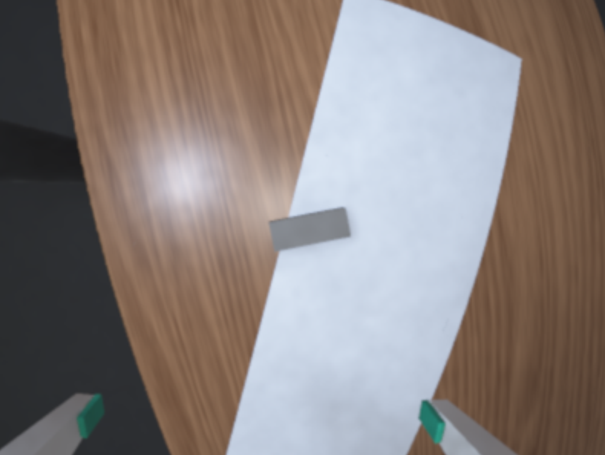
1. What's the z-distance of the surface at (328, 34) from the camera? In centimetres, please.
37.7cm.
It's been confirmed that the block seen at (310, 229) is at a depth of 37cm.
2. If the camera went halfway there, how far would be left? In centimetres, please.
18.5cm.
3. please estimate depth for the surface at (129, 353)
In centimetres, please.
111.5cm.
